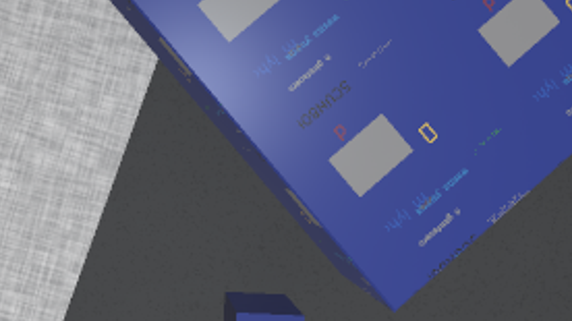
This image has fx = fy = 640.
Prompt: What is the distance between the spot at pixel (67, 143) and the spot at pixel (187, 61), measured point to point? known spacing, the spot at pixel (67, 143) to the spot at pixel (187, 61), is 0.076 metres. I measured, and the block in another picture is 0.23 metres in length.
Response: 0.076 metres

